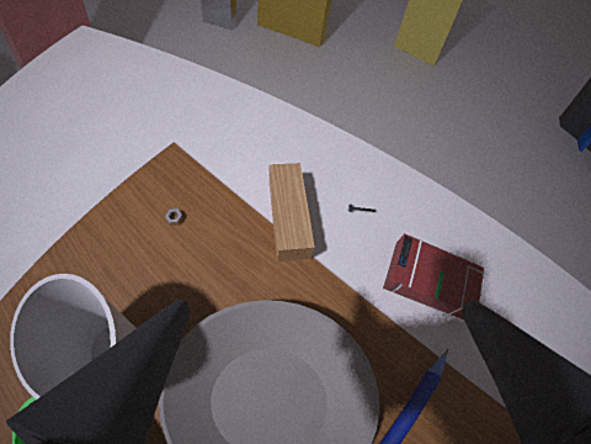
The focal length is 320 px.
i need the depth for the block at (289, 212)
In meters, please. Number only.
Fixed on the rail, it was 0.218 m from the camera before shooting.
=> 0.218
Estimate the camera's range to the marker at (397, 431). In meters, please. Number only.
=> 0.163
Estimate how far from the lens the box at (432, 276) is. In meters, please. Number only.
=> 0.208
